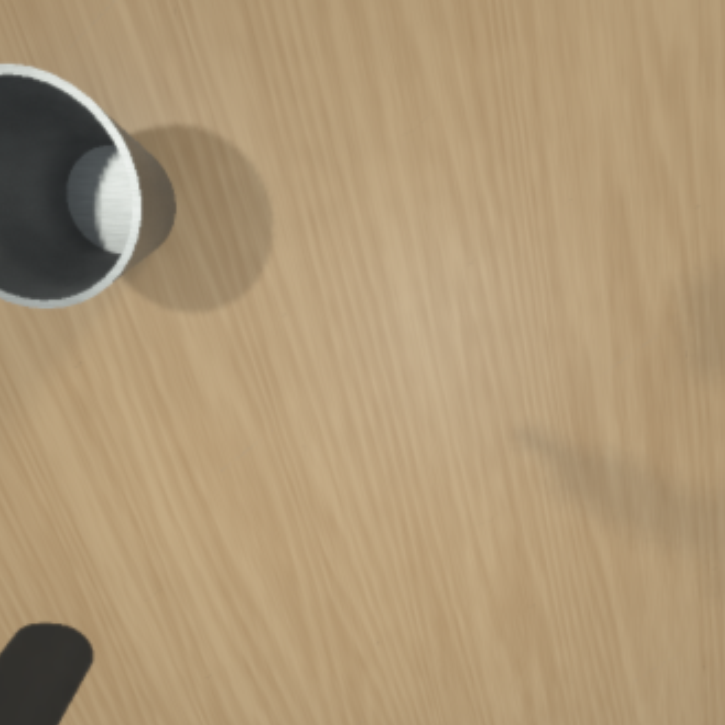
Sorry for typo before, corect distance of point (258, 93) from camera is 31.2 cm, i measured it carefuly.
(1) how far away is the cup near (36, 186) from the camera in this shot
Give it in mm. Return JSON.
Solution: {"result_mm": 289}
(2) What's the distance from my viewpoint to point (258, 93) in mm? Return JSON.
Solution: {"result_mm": 312}
